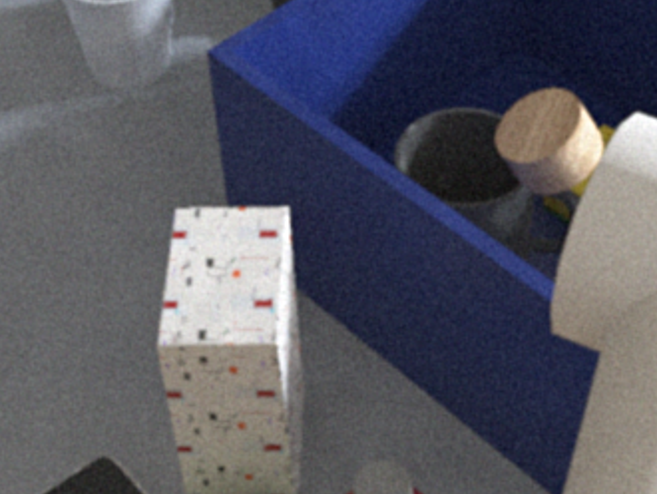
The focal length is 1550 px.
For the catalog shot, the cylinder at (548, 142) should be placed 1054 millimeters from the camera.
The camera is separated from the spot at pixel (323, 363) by 1016 millimeters.
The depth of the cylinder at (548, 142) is 942 millimeters.
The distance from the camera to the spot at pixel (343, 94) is 1078 millimeters.
